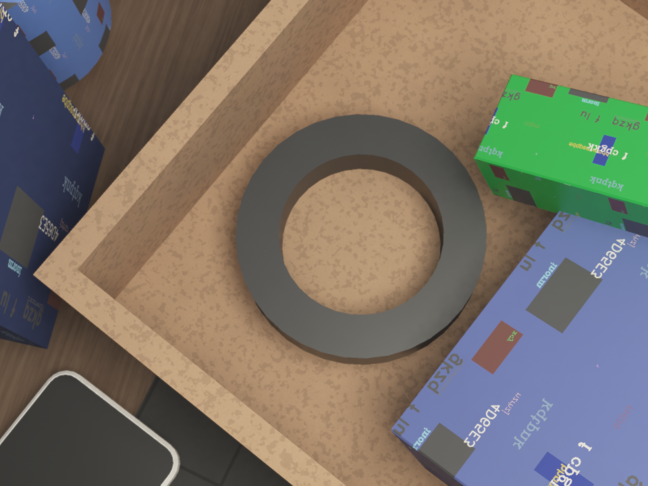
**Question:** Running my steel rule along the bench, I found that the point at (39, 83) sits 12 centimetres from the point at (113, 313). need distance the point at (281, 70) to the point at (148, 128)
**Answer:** 10 centimetres

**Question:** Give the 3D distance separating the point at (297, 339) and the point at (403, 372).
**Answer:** 7 centimetres

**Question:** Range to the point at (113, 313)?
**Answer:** 59 centimetres

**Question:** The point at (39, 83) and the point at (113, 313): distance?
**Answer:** 12 centimetres

